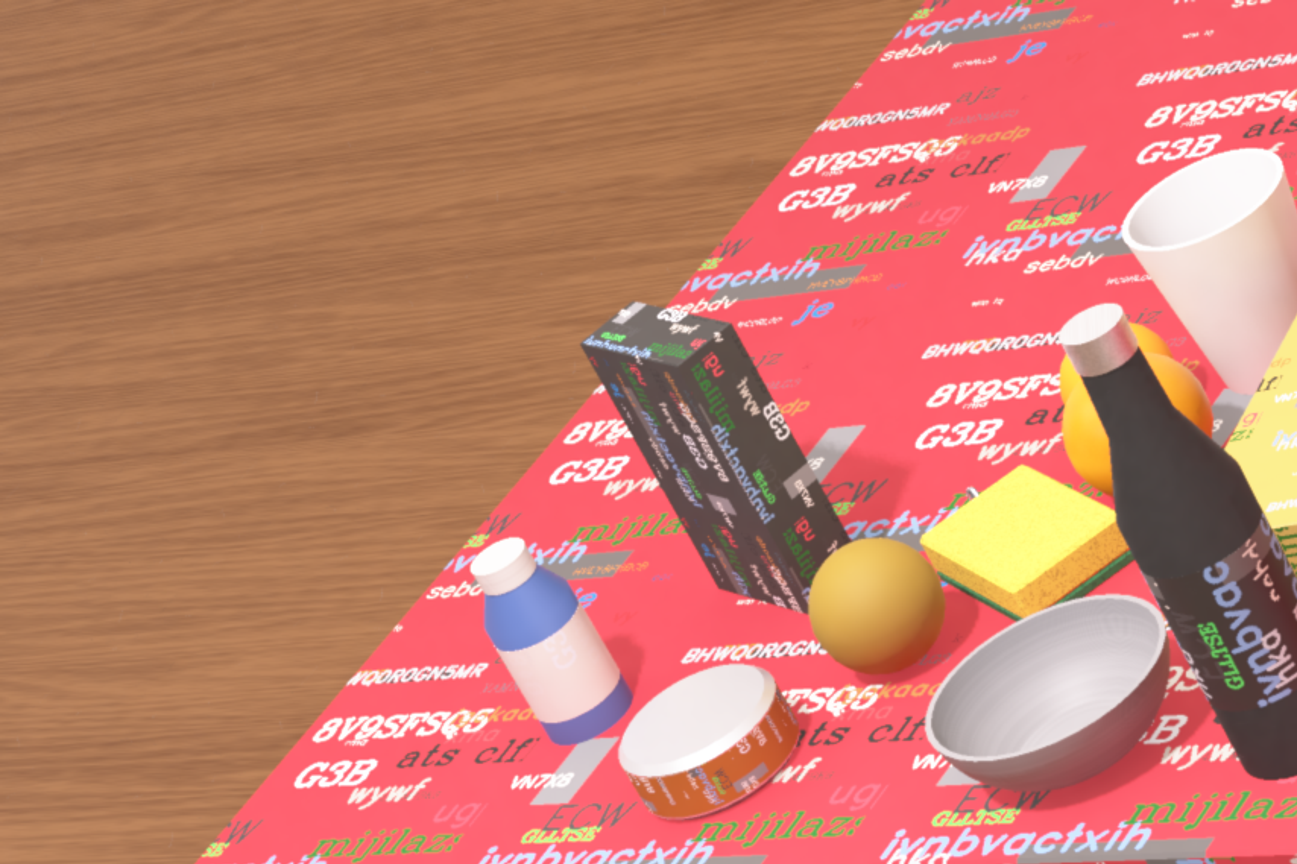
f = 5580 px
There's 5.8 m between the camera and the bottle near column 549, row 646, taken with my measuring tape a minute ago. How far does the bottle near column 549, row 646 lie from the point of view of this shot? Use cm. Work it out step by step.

Depth = 580.0 cm (given)
No estimate is needed, so the answer is 580.0 cm.
